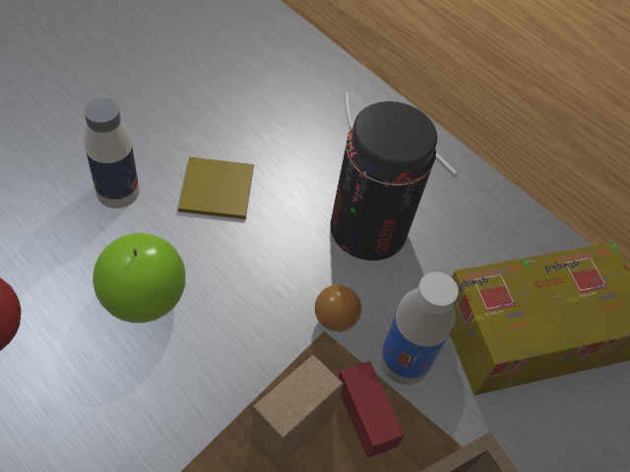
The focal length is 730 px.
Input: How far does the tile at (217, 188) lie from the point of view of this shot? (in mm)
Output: That's 744 mm.
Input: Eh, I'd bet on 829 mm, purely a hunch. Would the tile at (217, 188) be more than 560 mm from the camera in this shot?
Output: Yes
